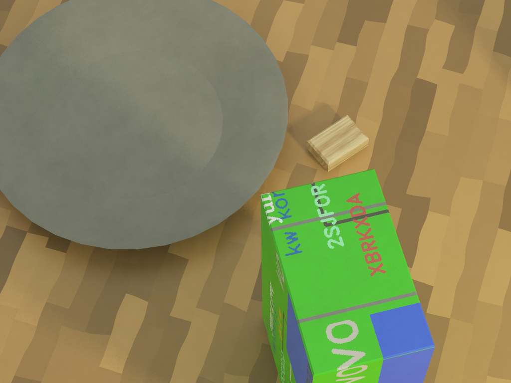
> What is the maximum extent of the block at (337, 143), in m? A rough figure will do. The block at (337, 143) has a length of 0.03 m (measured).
0.03 m.
